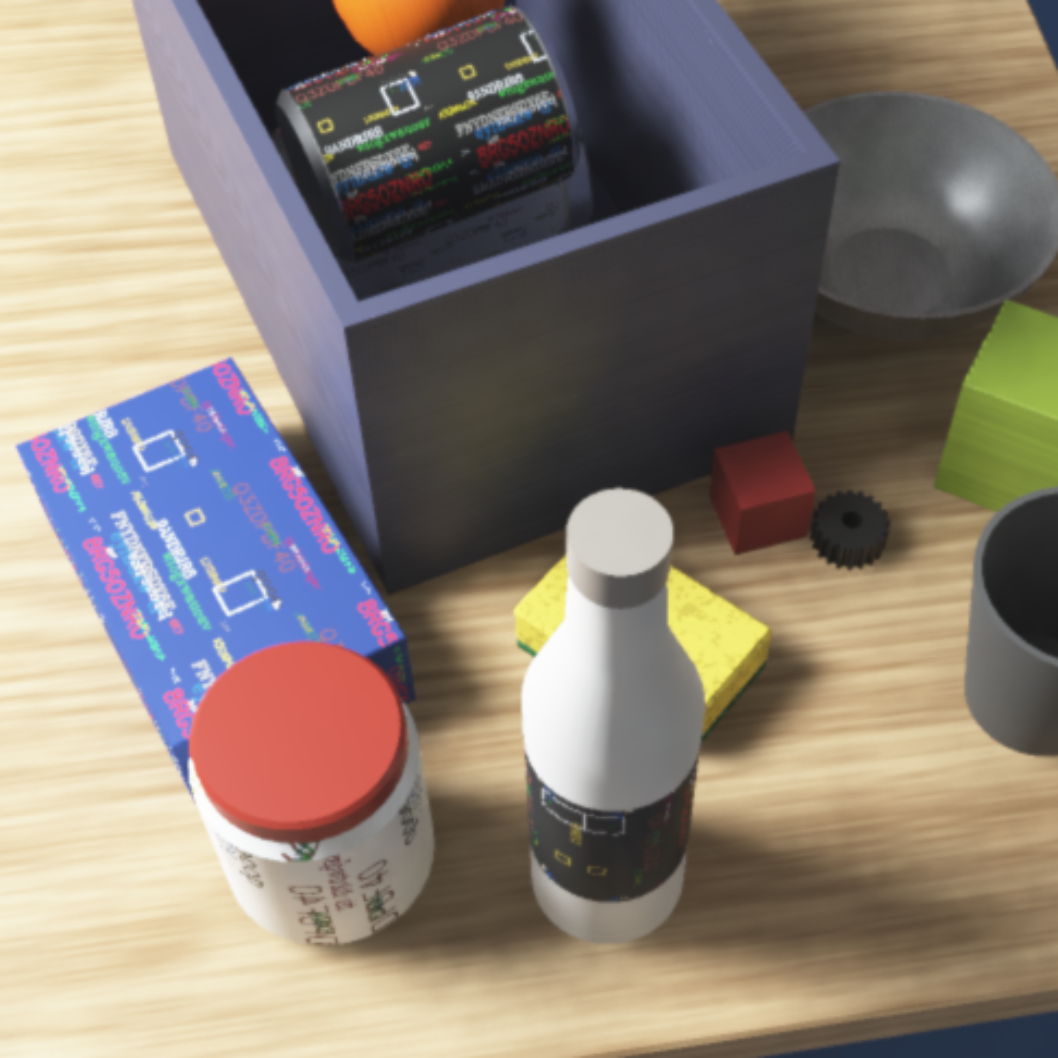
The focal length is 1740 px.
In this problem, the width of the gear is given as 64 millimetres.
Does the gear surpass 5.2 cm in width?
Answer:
yes
